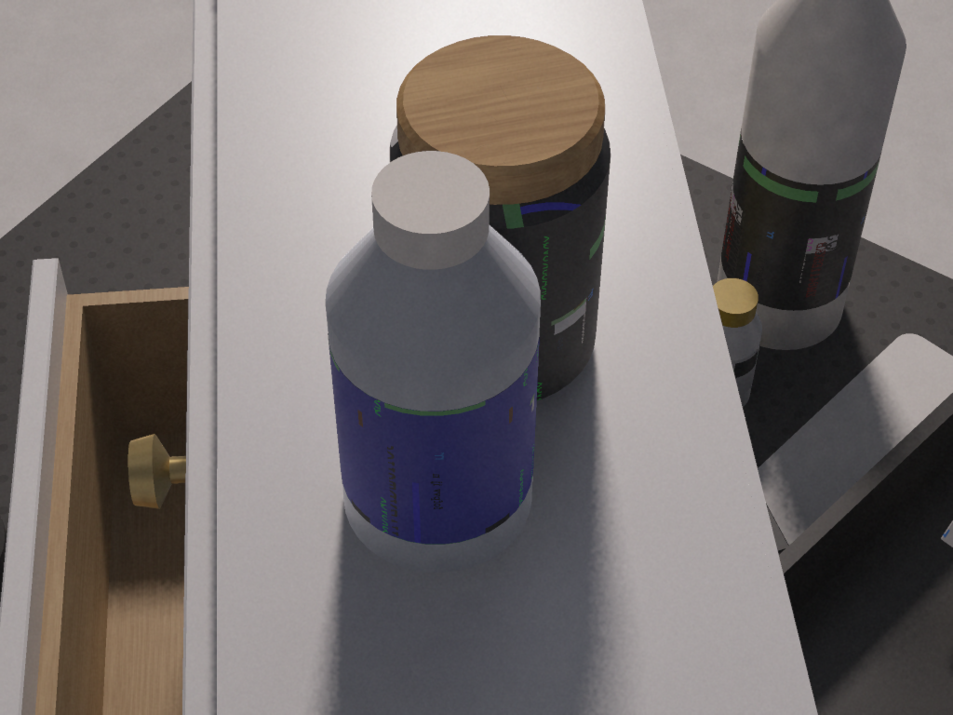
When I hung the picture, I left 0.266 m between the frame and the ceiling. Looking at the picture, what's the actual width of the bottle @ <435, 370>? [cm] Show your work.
Distance ≈ 47.9 cm
Edge pixels: (330, 361), (537, 361)
Size in the image = 537 - 330 = 207 px
Focal length ≈ 1760 px
Physical size = distance × size in the image / focal length = 47.9 × 207 / 1760 = 5.6 cm
